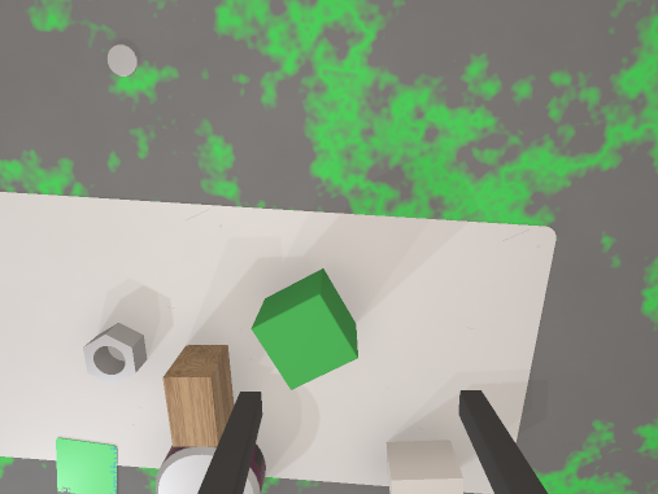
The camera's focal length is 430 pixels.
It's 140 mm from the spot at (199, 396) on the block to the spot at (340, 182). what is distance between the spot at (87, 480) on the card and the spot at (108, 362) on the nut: approx. 99 mm
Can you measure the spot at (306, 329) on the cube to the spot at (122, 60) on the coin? approx. 170 mm
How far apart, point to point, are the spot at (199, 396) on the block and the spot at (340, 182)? 140 mm
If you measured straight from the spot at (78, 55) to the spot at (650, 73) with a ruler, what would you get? approx. 296 mm
